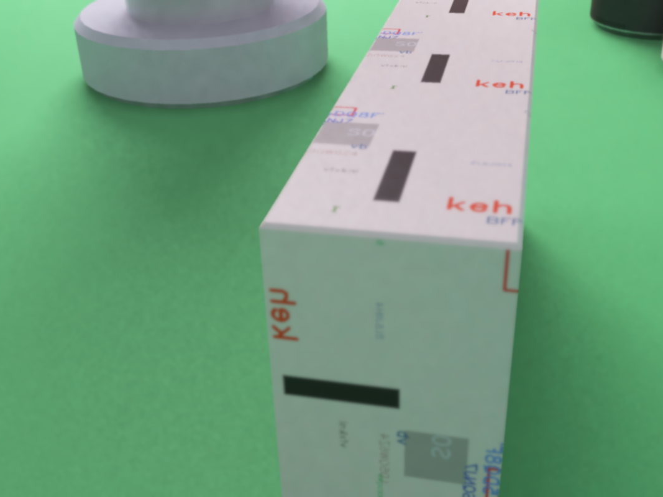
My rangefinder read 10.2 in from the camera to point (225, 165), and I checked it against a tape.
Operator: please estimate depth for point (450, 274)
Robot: 3.6 in
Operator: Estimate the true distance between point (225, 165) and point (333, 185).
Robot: 6.4 in
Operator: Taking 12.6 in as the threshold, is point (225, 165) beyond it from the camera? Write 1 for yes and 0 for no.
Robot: 0
